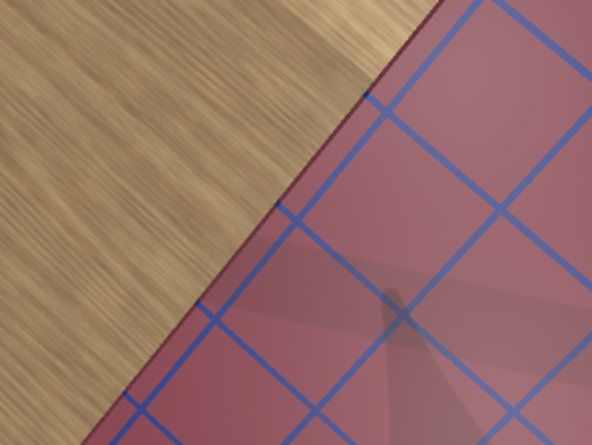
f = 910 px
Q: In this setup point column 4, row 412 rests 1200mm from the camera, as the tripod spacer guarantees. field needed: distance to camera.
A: 1200mm
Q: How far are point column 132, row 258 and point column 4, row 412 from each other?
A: 293mm
